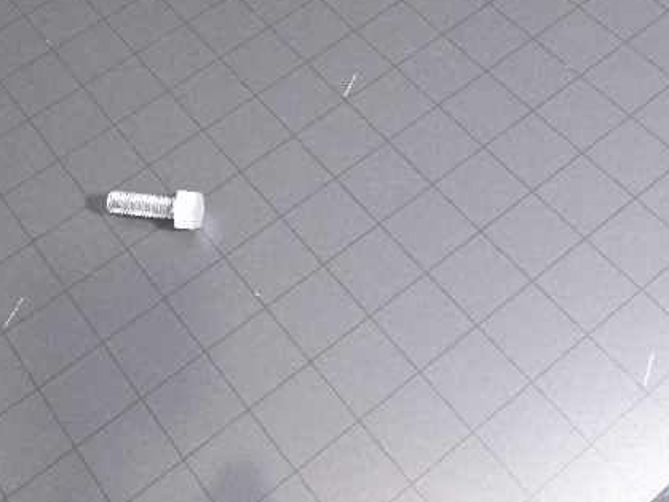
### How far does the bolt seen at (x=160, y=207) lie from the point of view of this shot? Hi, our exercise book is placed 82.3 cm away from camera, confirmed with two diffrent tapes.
Roughly 32.9 cm.

